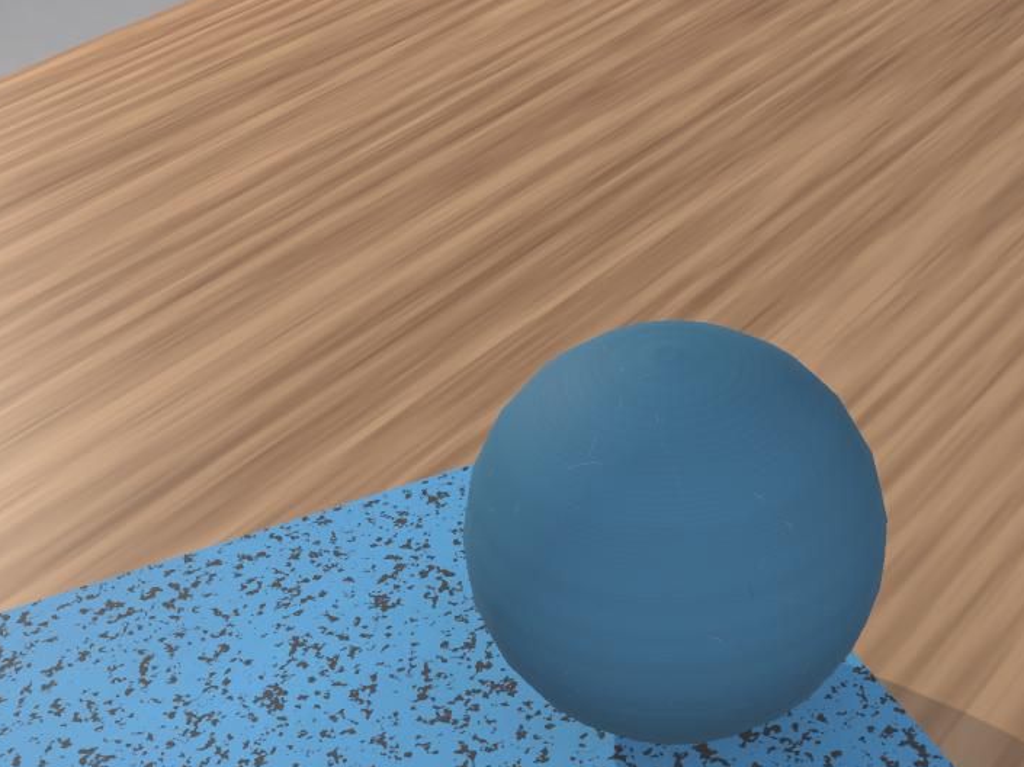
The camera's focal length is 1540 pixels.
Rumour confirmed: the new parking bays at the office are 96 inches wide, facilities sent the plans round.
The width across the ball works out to 2.1 inches.
